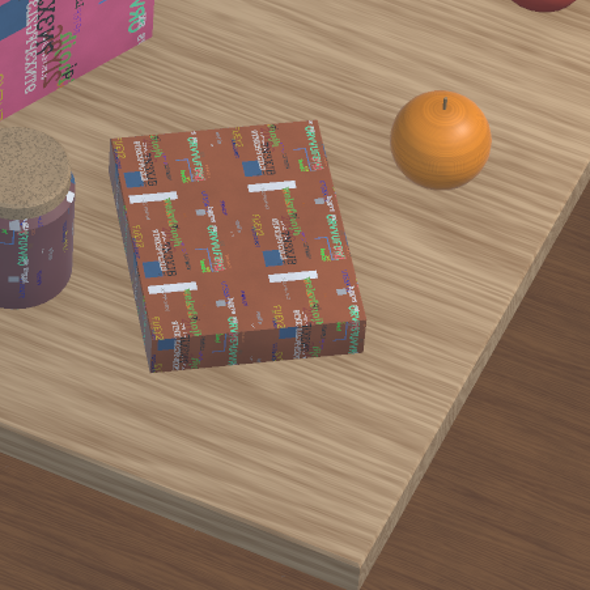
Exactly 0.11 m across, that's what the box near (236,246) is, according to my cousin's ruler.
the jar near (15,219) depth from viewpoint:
2.39 m
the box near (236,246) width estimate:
0.11 m
